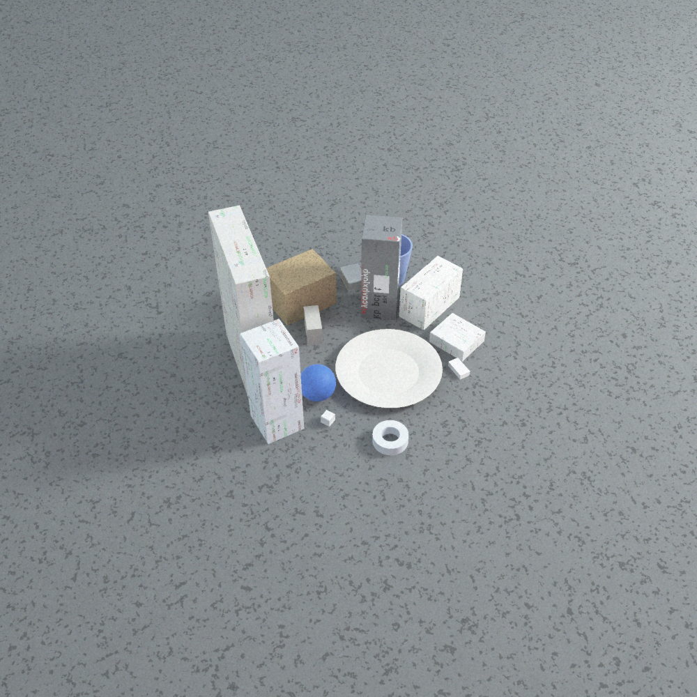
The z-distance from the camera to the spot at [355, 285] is 1.75 metres.
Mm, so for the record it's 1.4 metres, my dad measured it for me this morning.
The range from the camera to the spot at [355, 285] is 1.4 metres.
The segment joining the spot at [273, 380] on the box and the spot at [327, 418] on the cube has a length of 0.13 metres.
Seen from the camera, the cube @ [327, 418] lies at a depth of 1.21 metres.
